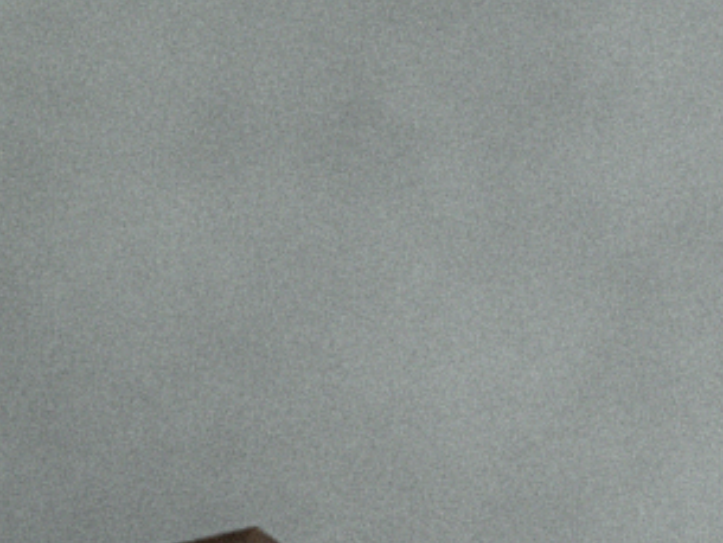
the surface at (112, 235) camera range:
21.1 cm
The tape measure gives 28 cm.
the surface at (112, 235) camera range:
28 cm
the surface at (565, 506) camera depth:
26.6 cm
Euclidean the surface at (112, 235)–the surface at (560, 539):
11.2 cm
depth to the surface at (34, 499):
26.6 cm
